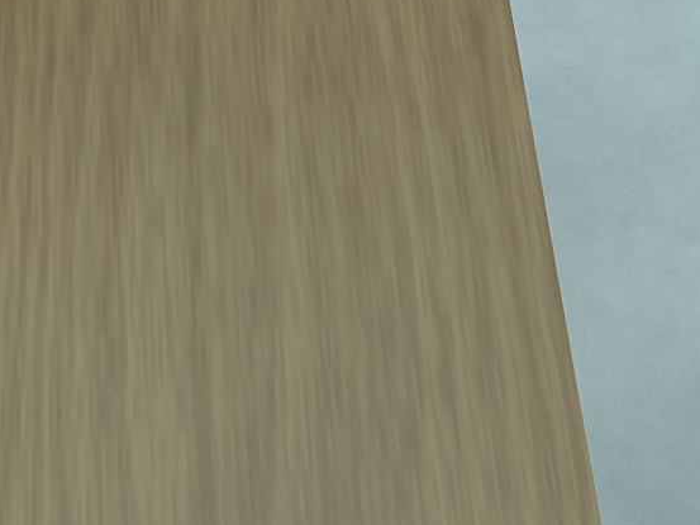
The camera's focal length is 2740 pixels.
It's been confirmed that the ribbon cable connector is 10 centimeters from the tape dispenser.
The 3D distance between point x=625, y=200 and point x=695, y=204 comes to 2.2 centimeters.
